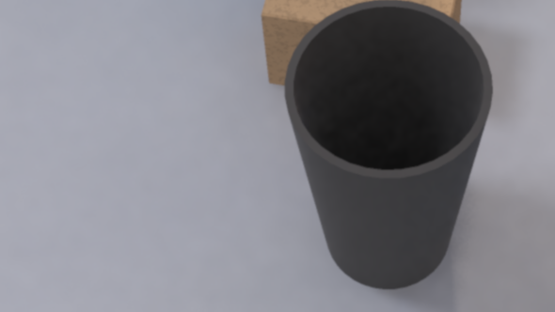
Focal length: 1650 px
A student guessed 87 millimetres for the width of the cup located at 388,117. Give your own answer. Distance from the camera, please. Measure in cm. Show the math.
Actual span ≈ 6.7 cm
Edge pixels: (288, 112), (471, 168)
Span in the image = √((471 − 288)² + (168 − 112)²) = 191 px
Depth = focal length × actual span / span in the image = 1650 × 6.7 / 191 = 57.9 cm
